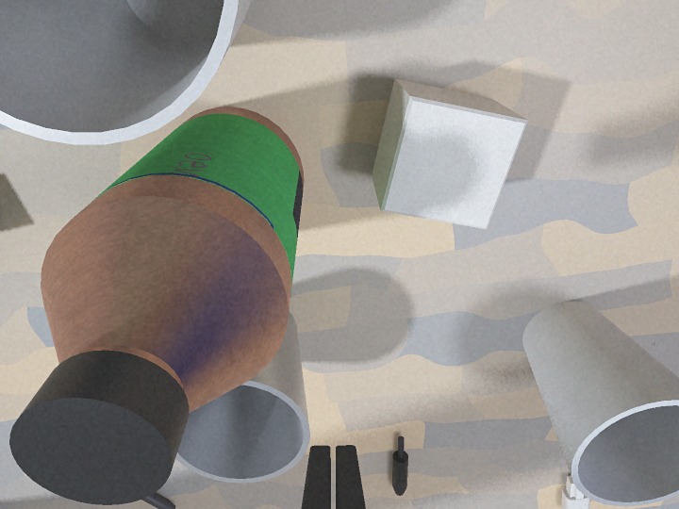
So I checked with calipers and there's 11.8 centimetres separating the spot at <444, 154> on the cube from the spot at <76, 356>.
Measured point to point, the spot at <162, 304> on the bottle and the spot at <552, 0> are 16.6 centimetres apart.
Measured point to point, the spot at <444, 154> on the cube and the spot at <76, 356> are 11.8 centimetres apart.
